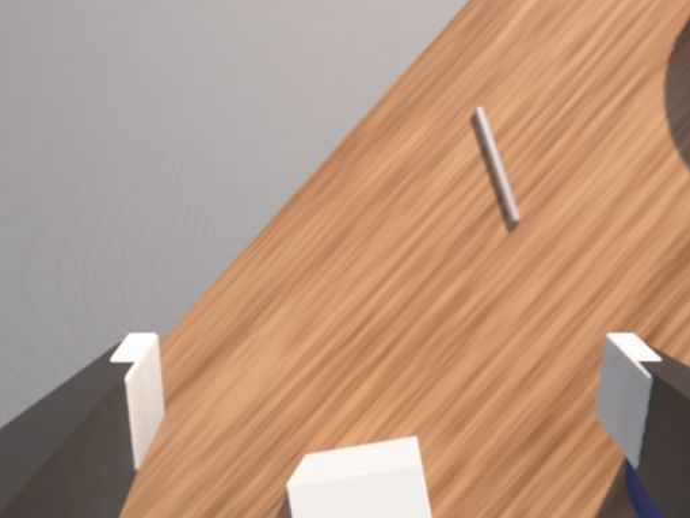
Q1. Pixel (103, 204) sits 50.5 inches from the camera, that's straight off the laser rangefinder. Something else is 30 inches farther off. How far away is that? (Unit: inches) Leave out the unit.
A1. 80.5

